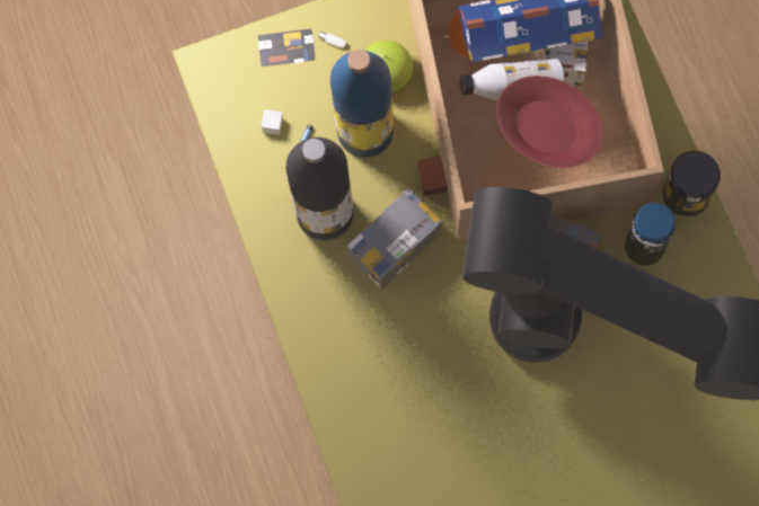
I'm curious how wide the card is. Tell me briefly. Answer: Something like 0.05 m.
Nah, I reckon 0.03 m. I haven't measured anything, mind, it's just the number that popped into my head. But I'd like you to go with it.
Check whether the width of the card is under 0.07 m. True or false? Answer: True
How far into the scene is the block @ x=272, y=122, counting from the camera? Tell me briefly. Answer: 2.91 m from the camera.
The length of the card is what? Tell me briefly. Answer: 0.08 m end to end.
